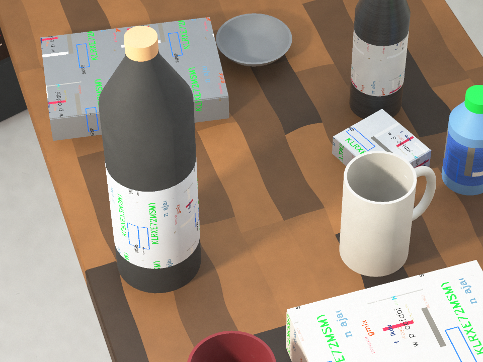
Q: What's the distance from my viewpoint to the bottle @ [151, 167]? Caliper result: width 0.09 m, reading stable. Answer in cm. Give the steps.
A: Real span ~ 9.0 cm (as stated)
Edge pixels: (105, 161), (196, 157)
Span in pixels = sqrt((196 - 105)**2 + (161 - 157)**2) = 91 px
Focal length ~ 1440 px
Distance from the camera = focal length * real span / span in pixels = 1440 * 9.0 / 91 = 142.4 cm
